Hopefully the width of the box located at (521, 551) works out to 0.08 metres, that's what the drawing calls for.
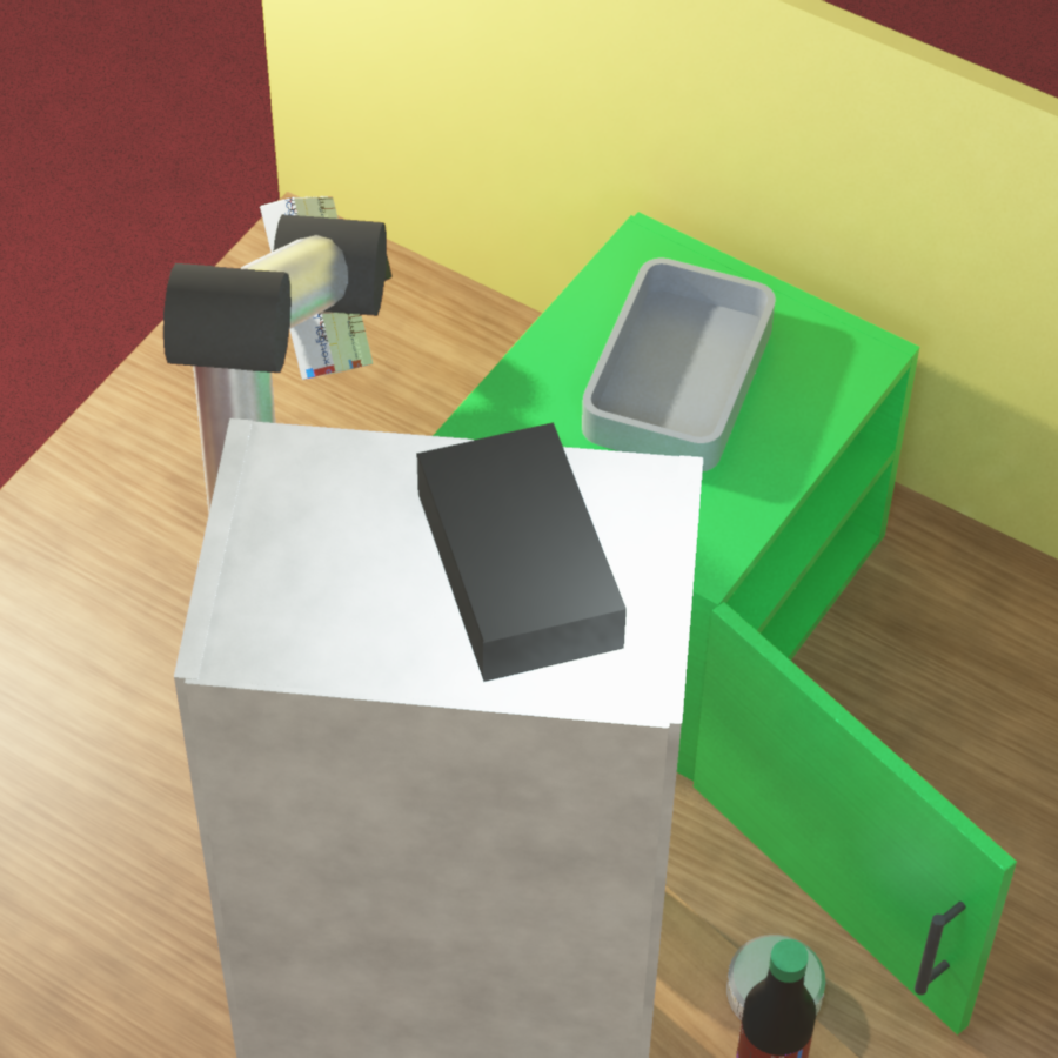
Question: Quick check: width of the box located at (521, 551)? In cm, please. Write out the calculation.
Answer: Distance ≈ 172.2 cm
Opposite edges: (447, 576), (594, 525)
Apparent size = √((594 − 447)² + (576 − 525)²) = 156 px
Focal length ≈ 2740 px
Physical size = distance × apparent size ÷ focal length = 172.2 × 156 ÷ 2740 = 9.8 cm
